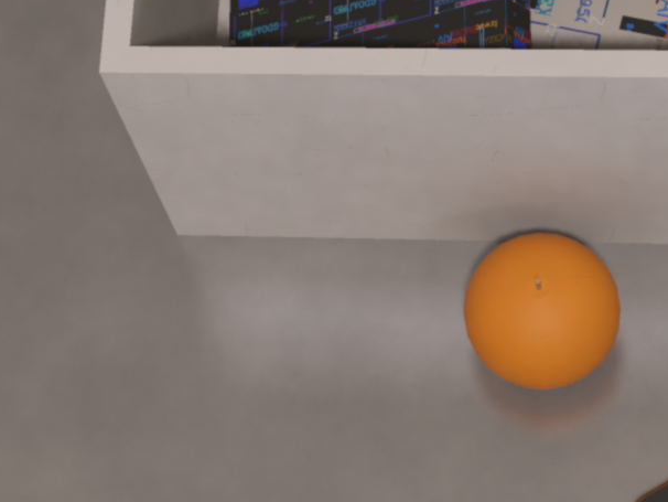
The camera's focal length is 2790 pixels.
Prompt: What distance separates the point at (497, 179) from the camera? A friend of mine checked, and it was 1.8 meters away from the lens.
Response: 1.8 meters

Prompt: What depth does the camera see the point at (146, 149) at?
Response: about 1.79 meters

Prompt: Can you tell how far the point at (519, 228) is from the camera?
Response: about 1.89 meters

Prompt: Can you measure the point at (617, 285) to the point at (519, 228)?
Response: about 0.08 meters

